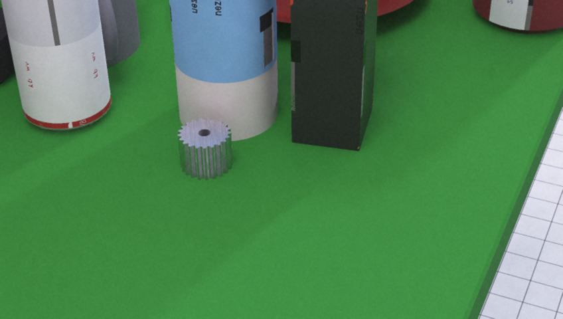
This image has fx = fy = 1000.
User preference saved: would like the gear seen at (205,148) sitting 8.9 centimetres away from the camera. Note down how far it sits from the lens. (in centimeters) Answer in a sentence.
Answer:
I'd say 54.4 centimetres.
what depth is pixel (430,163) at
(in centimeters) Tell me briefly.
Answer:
Maybe 56.7 centimetres.
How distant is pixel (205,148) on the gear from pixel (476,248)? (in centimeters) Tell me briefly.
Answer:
About 15.3 centimetres.
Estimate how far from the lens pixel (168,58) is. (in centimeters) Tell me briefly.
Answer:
Maybe 66.4 centimetres.
